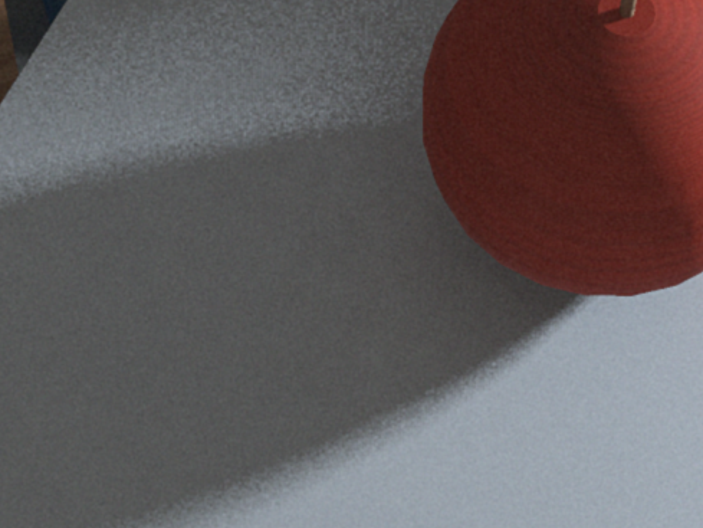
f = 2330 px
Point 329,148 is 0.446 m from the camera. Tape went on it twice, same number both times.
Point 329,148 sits 0.446 m from the camera.
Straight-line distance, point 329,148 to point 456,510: 0.078 m.
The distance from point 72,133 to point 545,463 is 0.112 m.
